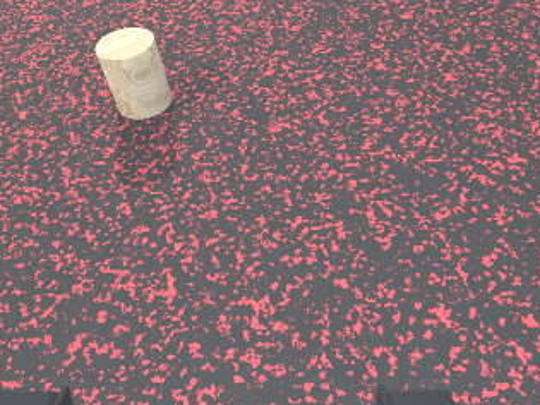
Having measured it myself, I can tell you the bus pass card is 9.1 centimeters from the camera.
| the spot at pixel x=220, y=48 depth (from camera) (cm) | 32 |
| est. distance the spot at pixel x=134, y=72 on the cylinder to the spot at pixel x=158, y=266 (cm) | 10.5 |
